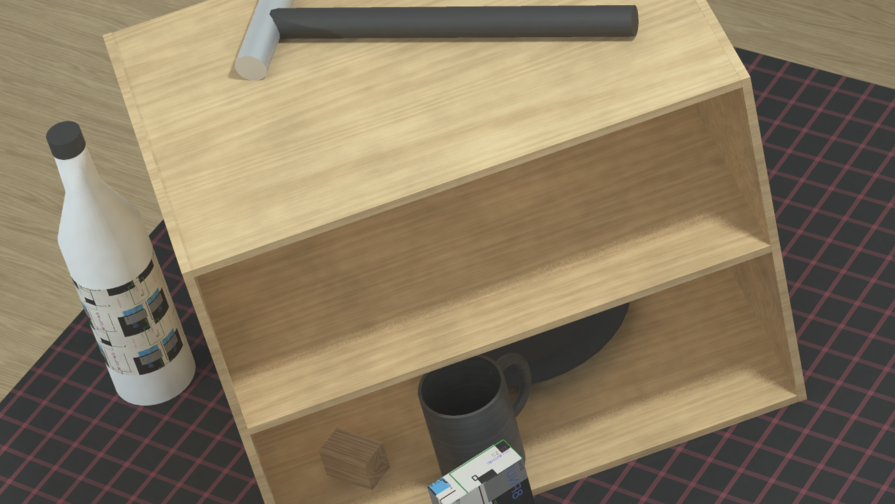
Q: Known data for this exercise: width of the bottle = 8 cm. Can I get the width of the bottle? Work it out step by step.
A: Physical size ≈ 8.0 cm (from the question)
There's nothing to calculate: the width is 8.0 cm.
